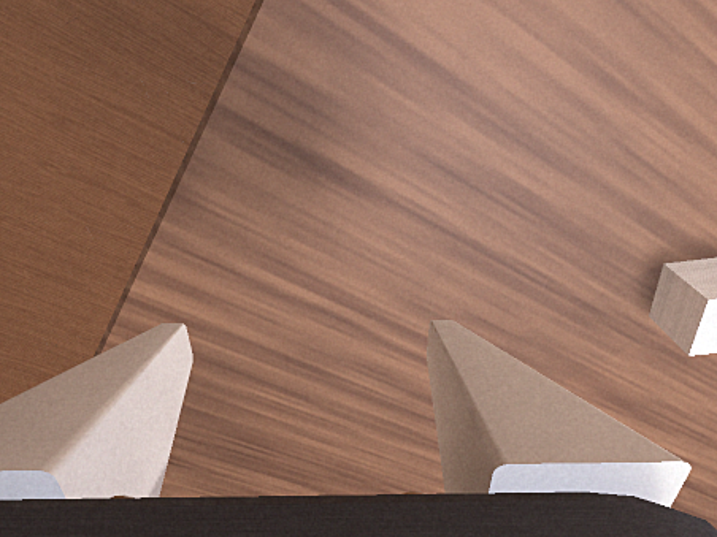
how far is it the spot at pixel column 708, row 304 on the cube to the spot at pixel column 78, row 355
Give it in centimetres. about 150.1 centimetres
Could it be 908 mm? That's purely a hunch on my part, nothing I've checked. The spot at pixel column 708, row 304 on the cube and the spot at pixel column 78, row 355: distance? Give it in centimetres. about 150.1 centimetres
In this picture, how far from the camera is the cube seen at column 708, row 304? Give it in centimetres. about 16 centimetres
